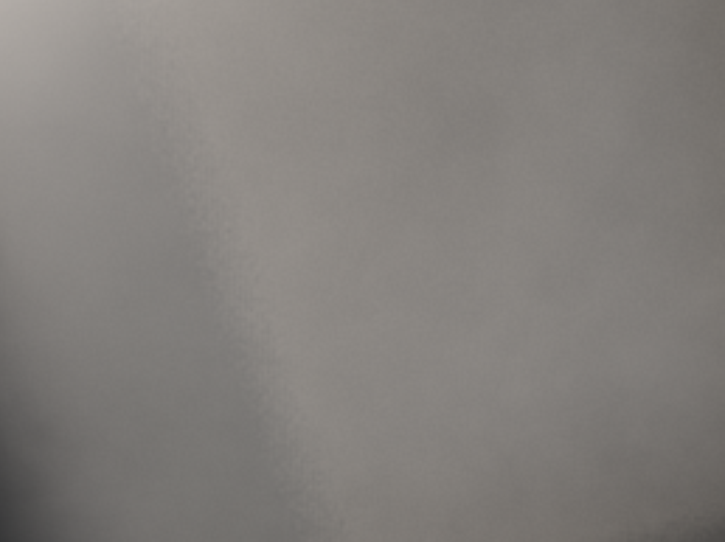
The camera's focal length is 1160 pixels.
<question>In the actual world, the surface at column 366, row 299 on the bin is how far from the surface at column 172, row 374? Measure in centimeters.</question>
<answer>5.4</answer>
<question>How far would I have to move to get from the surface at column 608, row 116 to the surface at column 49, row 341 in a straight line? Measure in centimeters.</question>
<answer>15.1</answer>
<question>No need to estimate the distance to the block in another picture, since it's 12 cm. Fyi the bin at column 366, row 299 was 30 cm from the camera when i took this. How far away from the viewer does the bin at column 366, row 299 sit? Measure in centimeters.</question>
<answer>30</answer>
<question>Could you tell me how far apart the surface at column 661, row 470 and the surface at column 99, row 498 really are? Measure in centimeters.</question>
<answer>15.4</answer>
